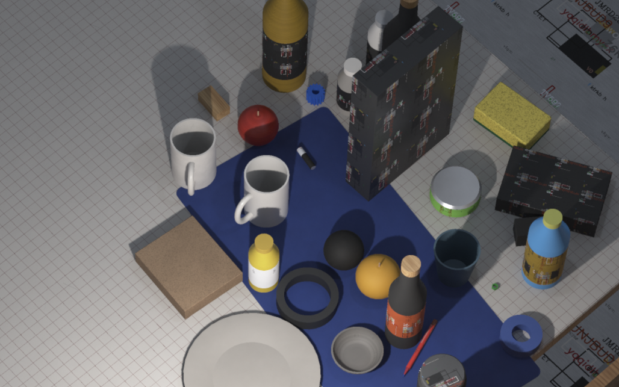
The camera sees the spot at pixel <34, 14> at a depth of 4.4 m.
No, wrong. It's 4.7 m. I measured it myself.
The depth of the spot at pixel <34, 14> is 4.7 m.
